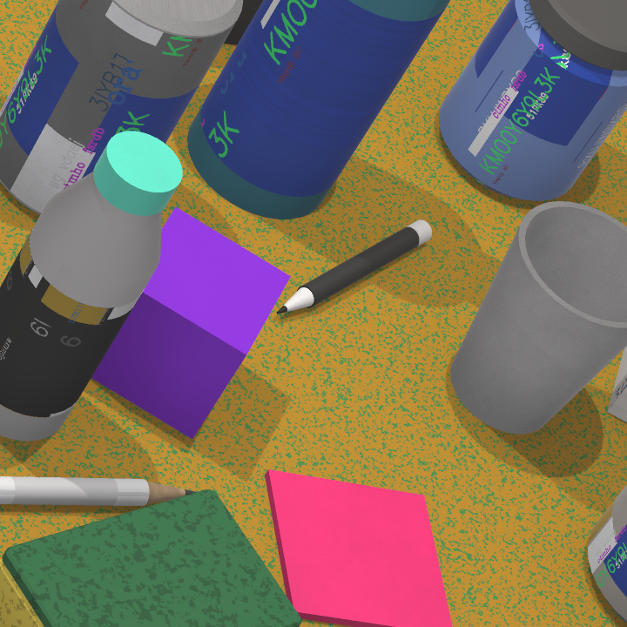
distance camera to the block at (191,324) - 4.4 feet
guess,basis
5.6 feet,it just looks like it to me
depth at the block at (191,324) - 4.4 feet
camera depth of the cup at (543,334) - 4.6 feet
